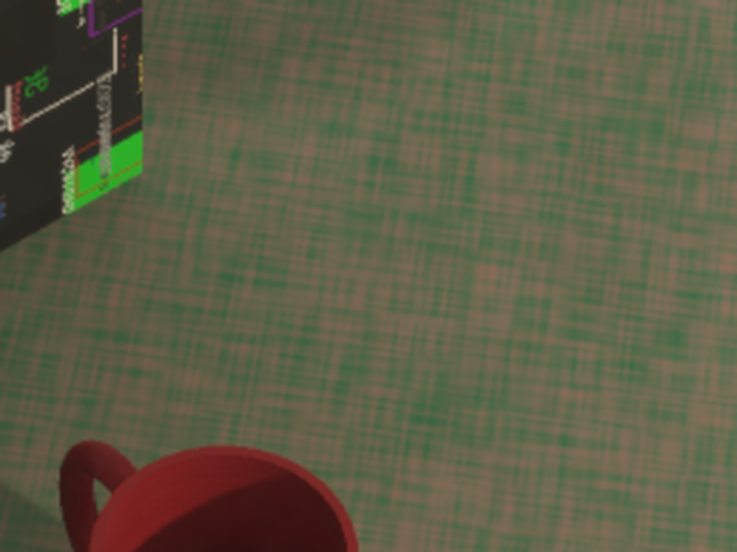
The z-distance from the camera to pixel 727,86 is 1167 mm.
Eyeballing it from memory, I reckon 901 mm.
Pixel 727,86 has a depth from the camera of 1167 mm.
